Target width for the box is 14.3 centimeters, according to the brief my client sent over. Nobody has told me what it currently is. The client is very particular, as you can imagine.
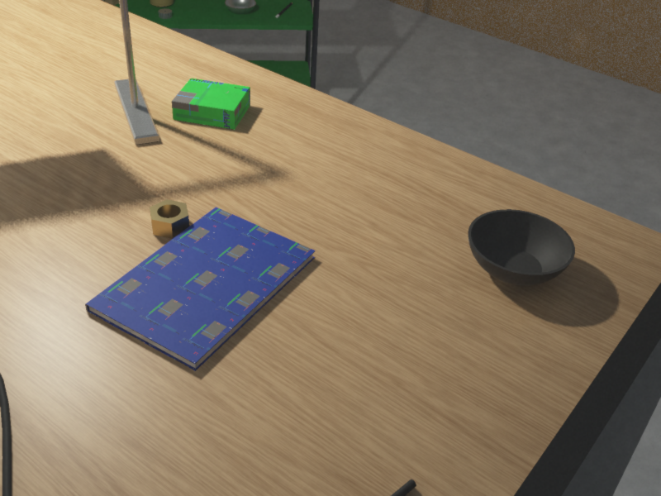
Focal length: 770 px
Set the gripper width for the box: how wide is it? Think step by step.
Depth ≈ 100.2 cm
Opposite edges: (174, 97), (247, 109)
Size in pixels = √((247 − 174)² + (109 − 97)²) = 74 px
True size = depth × size in pixels / focal length = 100.2 × 74 / 770 = 9.6 cm
